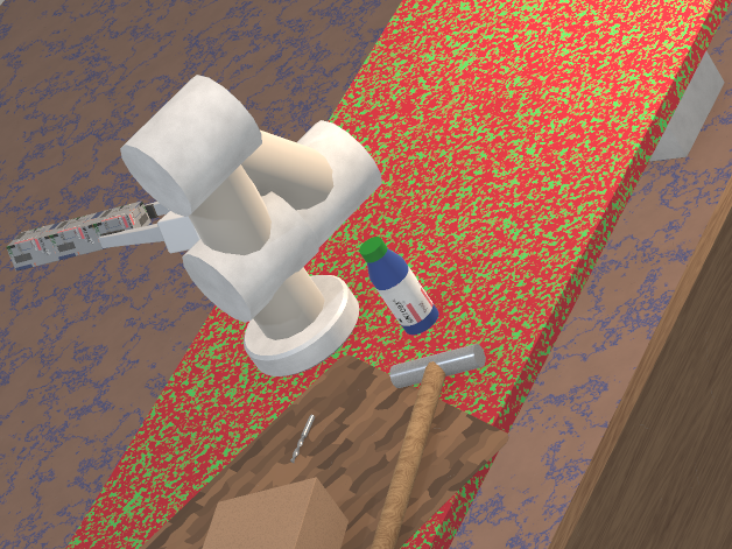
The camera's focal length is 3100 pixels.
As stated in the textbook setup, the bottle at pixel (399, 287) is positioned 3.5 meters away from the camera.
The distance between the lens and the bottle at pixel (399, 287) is 3.5 meters.
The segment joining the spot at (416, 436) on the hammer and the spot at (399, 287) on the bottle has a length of 0.2 meters.
